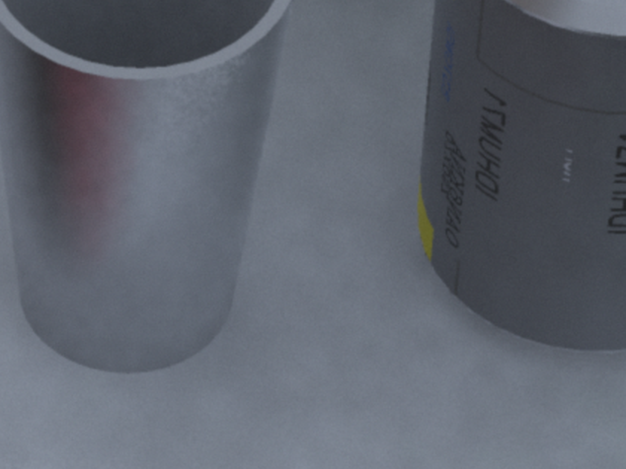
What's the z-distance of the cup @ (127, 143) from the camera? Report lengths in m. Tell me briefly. Close to 1.37 metres.
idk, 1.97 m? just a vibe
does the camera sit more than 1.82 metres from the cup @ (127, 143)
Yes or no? No
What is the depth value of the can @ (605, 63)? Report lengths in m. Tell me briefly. The camera is 1.38 metres from the can @ (605, 63).
